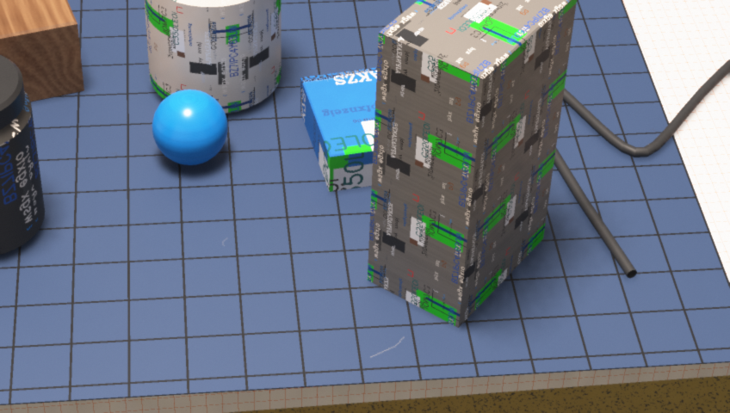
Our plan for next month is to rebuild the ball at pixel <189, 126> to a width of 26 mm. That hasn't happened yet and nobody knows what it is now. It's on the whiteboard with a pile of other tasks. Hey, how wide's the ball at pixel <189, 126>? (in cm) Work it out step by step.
Distance ≈ 94.7 cm
Opposite edges: (152, 127), (227, 127)
Span in pixels = 227 - 152 = 75 px
Focal length ≈ 1680 px
Real span = distance * span in pixels / focal length = 94.7 * 75 / 1680 = 4.2 cm
